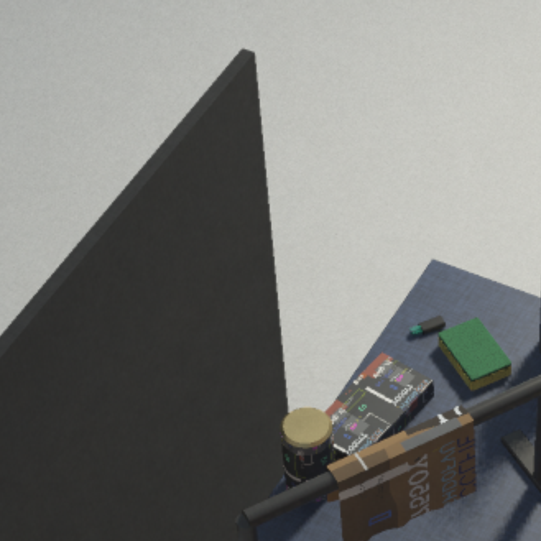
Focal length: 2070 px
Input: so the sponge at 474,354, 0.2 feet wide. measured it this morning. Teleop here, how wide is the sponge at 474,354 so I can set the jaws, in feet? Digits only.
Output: 0.2
